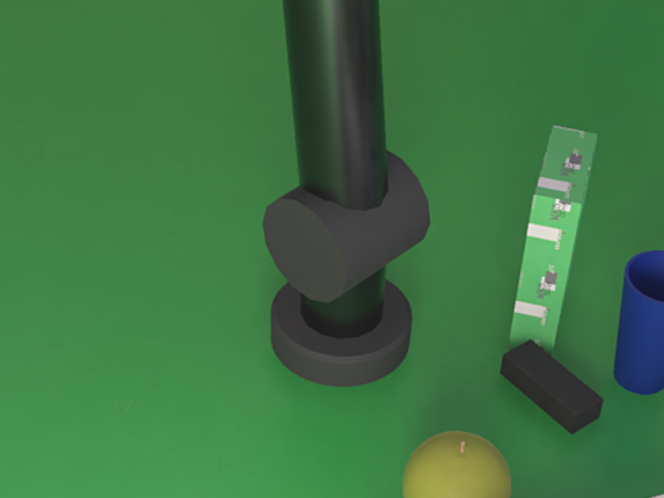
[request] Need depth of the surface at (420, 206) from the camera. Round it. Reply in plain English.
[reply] Close to 45 in.
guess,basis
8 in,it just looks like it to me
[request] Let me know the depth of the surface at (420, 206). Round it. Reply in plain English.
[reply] That's 45 in.
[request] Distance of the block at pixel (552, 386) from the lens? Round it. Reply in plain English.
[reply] It's roughly 47 in from the lens.
